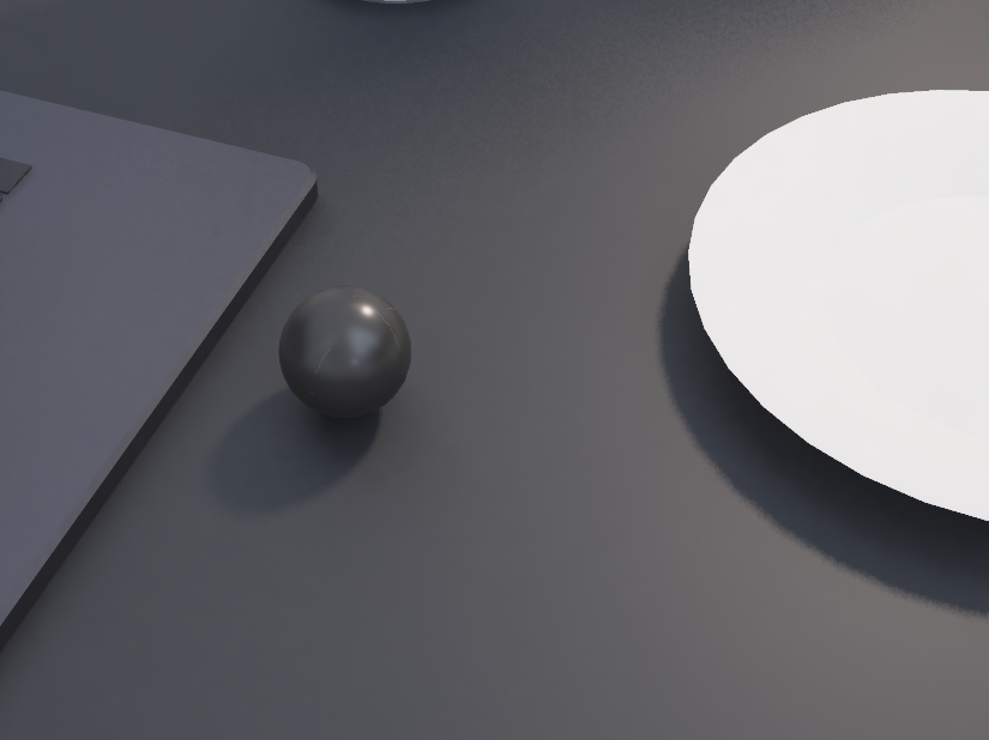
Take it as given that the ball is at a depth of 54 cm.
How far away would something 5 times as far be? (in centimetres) Going by the figure you gave, it's 270 cm.
